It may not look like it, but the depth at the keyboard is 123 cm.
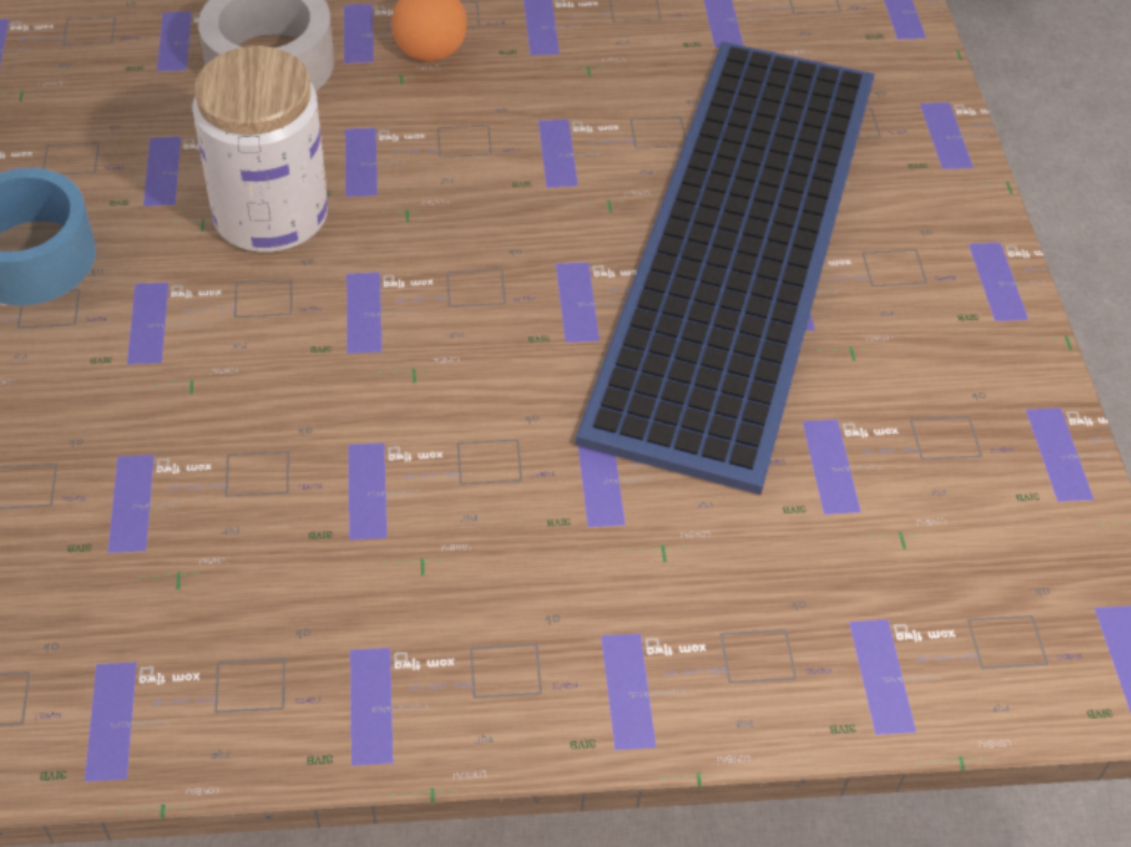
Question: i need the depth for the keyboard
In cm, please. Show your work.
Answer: Distance = 123.0 cm (given)
So the depth is 123.0 cm.
